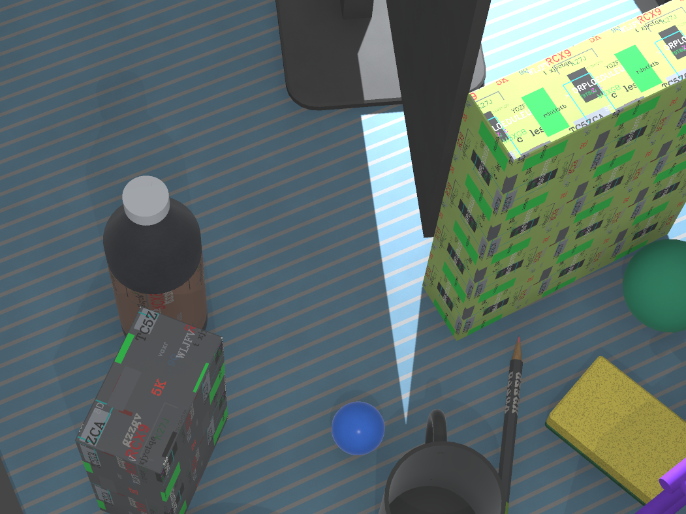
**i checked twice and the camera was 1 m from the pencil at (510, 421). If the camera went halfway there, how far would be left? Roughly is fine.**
0.5 m

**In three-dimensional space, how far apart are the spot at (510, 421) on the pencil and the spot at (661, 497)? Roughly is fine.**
~0.18 m

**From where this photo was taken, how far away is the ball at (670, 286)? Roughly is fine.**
~0.99 m

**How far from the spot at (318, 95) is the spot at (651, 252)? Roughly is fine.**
~0.27 m

